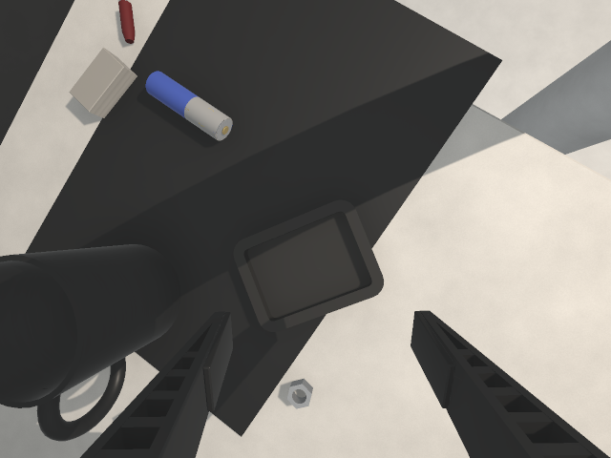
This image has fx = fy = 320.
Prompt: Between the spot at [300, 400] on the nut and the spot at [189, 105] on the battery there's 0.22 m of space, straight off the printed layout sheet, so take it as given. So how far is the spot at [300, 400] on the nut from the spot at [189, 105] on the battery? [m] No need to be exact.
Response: 0.22

